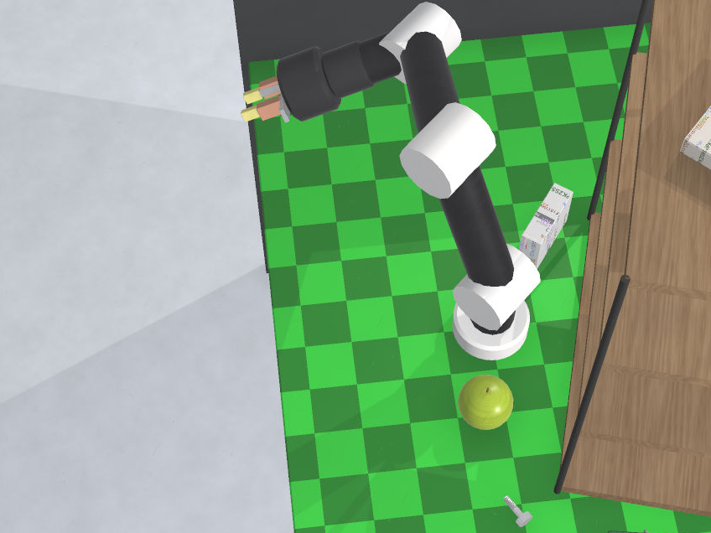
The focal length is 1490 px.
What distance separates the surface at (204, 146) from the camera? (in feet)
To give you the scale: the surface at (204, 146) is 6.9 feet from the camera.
That's 6.9 feet.

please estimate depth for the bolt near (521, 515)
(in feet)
4.4 feet from the camera.

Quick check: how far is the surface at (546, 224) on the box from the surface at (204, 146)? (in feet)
2.6 feet

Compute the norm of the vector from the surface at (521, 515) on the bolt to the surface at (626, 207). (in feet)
It comes to 1 foot.

